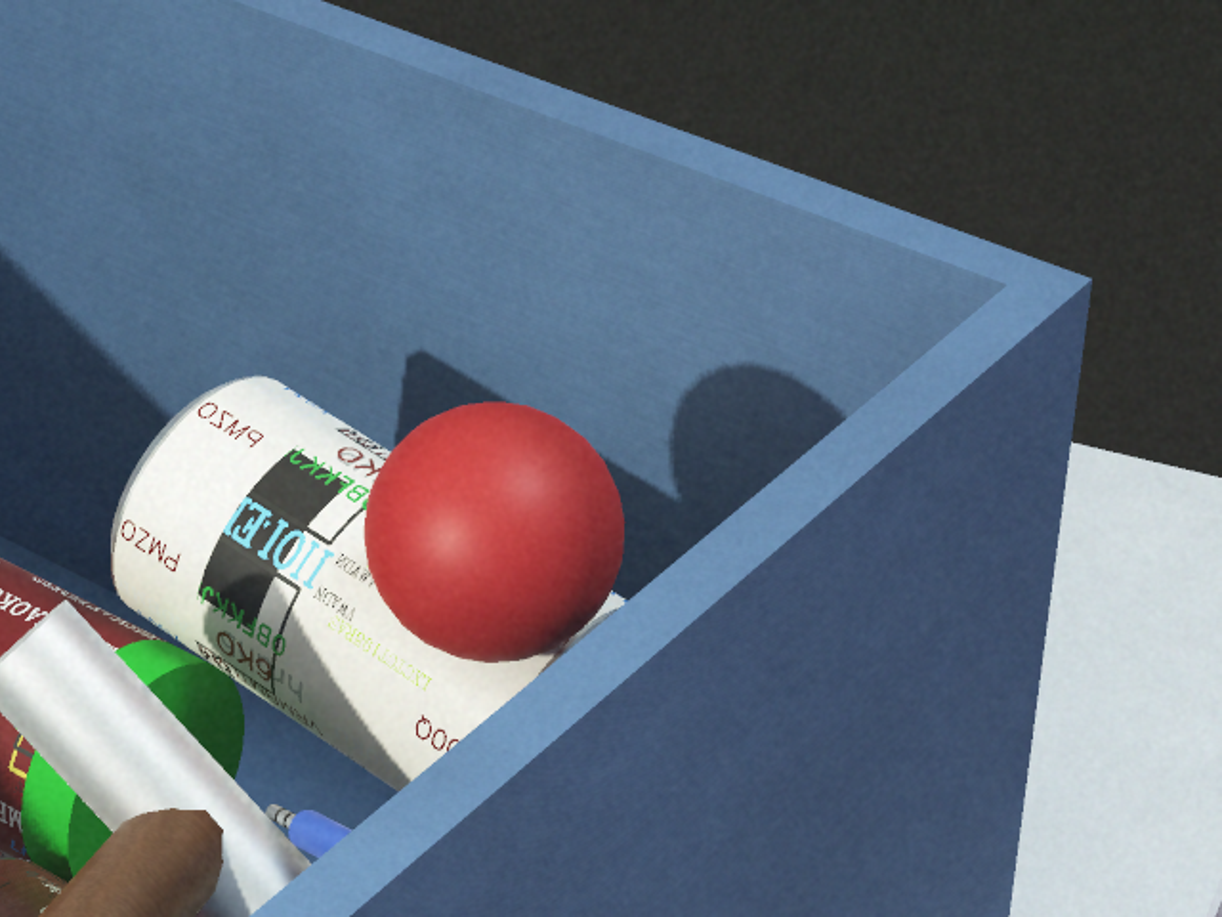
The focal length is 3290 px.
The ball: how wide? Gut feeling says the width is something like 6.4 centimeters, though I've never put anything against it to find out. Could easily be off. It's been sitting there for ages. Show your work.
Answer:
Depth ≈ 70.5 cm
Opposite edges: (378, 474), (610, 590)
Apparent span = √((610 - 378)² + (590 - 474)²) = 259 px
Actual span = depth · apparent span / focal length = 70.5 · 259 / 3290 = 5.5 cm
